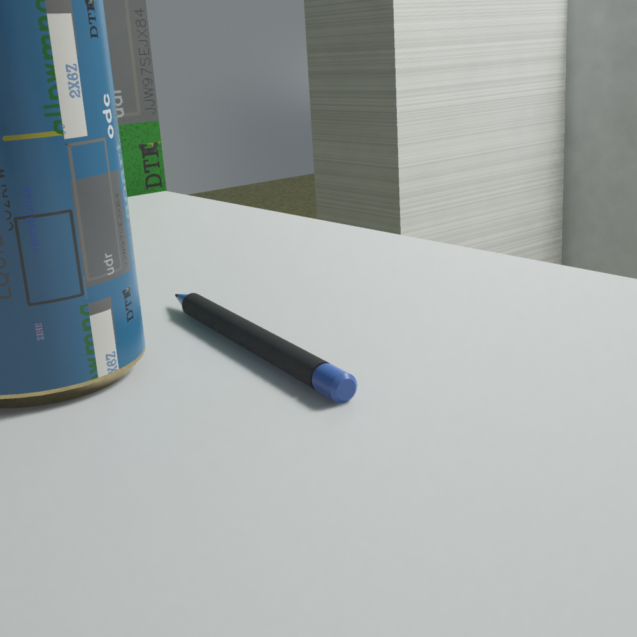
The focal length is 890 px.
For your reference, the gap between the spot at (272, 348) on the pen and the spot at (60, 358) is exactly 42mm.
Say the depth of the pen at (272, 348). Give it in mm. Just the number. 183
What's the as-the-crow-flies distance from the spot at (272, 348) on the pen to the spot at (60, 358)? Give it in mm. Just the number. 42
